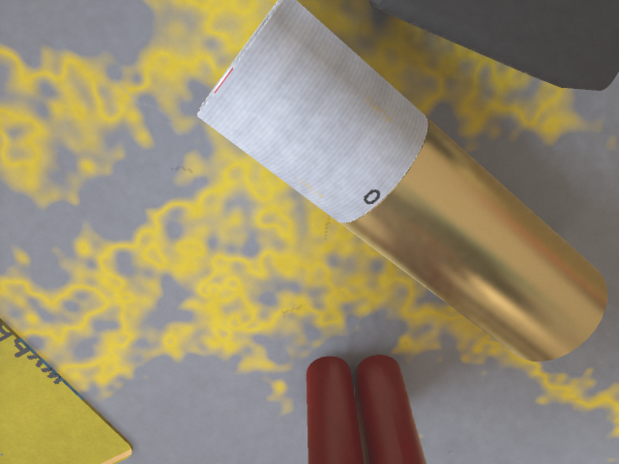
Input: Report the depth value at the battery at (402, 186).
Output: Approx. 7.2 cm
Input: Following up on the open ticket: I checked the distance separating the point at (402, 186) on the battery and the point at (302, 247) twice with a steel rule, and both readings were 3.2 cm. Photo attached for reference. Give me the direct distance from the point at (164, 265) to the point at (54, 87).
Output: Approx. 3.6 cm
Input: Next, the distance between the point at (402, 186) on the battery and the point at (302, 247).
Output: 3.2 cm
